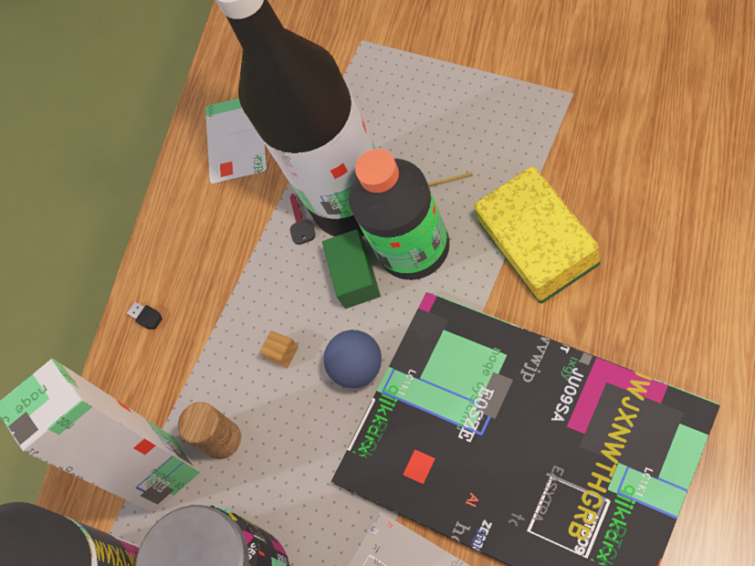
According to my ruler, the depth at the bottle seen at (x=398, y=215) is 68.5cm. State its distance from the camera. 68.5cm
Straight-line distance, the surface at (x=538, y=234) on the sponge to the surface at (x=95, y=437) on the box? Approximately 30.9cm
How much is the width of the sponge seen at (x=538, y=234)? Approximately 5.5cm
